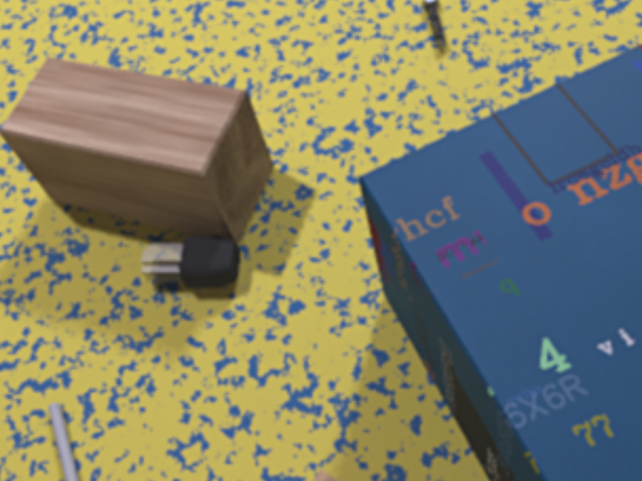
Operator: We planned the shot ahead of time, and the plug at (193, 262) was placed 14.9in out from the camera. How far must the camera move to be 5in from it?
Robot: That comes to 9.9in.
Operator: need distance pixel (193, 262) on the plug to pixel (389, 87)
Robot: I get 5.7in.
